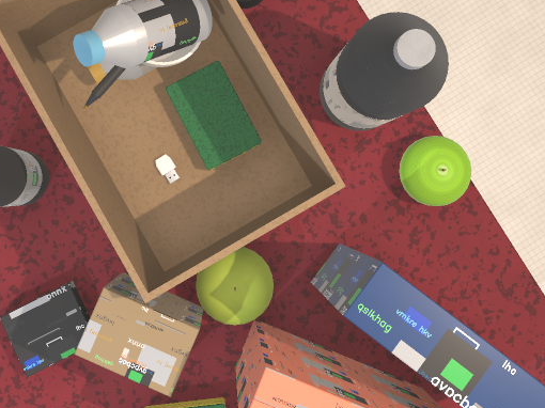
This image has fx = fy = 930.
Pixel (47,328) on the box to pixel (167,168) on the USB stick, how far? Somewhere around 8.3 inches.
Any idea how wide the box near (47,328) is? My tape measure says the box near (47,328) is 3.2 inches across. 3.2 inches
